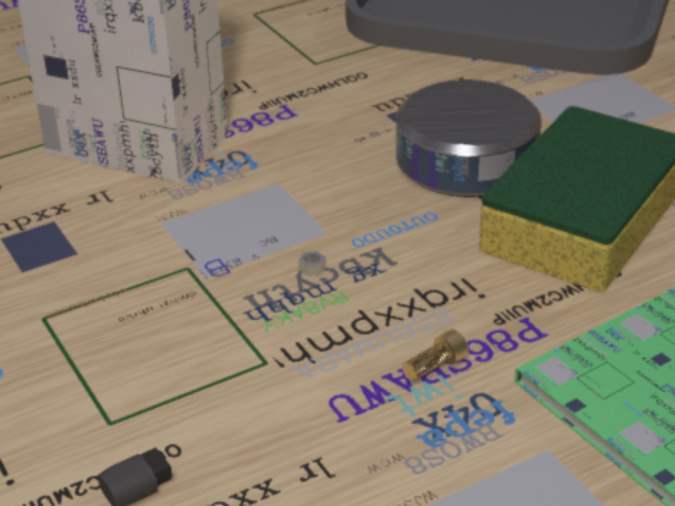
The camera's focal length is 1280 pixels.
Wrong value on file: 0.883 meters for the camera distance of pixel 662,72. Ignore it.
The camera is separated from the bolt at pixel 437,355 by 0.618 meters.
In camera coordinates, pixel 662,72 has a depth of 0.861 meters.
